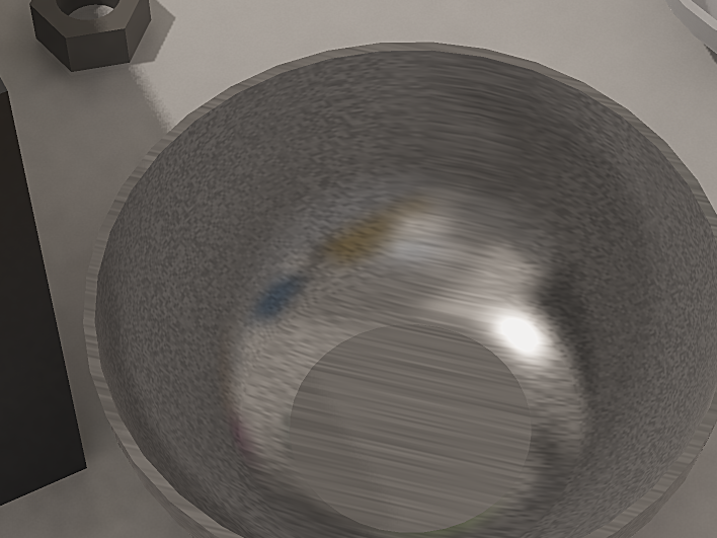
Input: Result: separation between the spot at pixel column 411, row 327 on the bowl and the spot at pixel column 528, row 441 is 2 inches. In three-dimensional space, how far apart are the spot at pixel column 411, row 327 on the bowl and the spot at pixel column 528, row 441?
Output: 2 inches.
